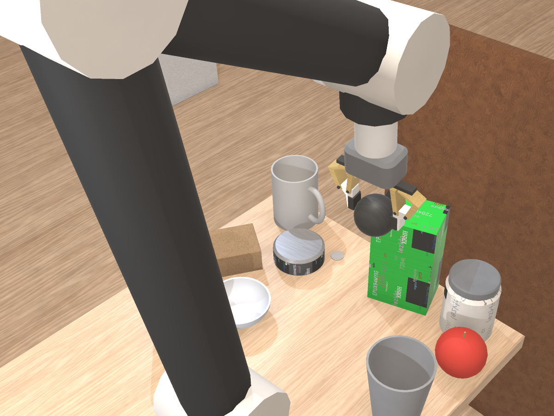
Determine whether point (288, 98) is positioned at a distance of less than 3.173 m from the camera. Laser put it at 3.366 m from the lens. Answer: no
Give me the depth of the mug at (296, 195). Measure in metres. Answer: 1.314 m
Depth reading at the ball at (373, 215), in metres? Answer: 1 m
